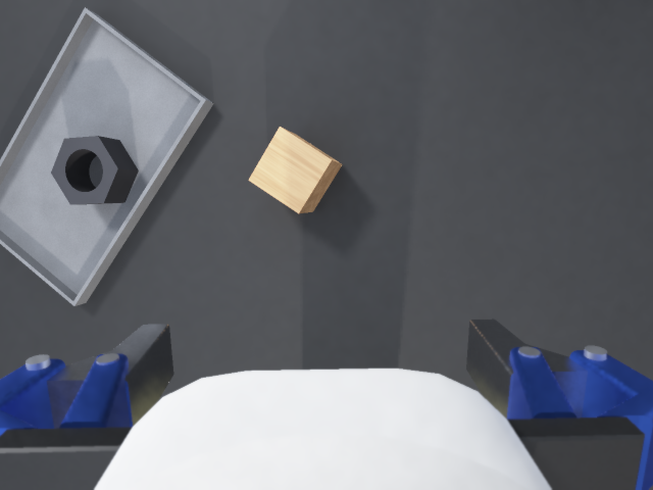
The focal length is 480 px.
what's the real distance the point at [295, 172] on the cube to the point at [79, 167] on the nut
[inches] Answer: 5.6 inches
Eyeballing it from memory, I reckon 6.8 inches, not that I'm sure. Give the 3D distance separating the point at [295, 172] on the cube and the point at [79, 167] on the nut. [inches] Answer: 5.6 inches
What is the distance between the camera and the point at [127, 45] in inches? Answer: 11.4 inches
